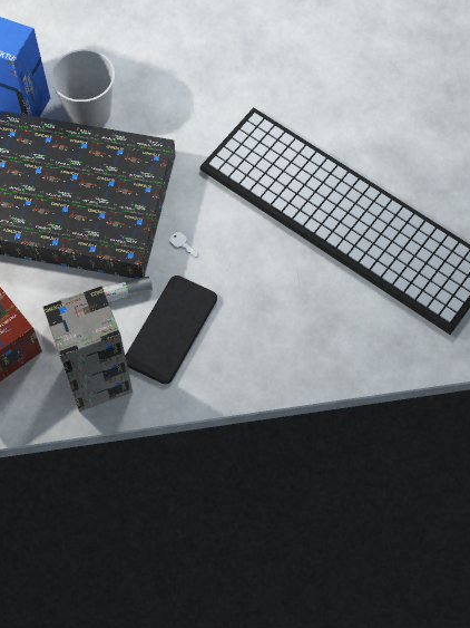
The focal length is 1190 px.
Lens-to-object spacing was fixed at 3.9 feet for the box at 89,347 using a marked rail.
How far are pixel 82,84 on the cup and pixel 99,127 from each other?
Measured in 3D, the distance from pixel 82,84 on the cup to pixel 99,127 is 0.3 feet.
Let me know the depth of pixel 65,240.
Pixel 65,240 is at a depth of 4.5 feet.
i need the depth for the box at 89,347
The camera is separated from the box at 89,347 by 3.9 feet.
